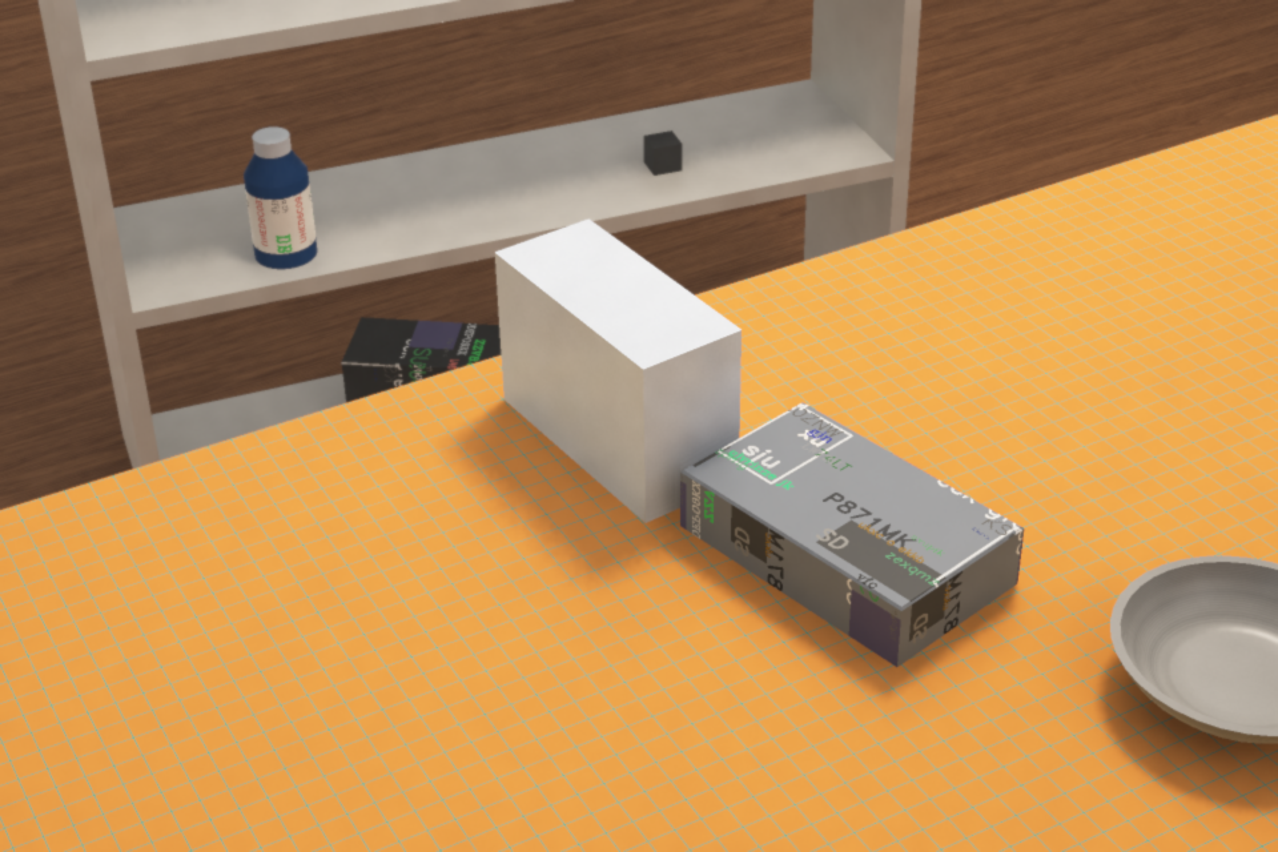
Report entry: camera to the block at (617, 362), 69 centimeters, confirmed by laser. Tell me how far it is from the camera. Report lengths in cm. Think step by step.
Depth ≈ 69.0 cm (given)
There's nothing to calculate: the depth is 69.0 cm.
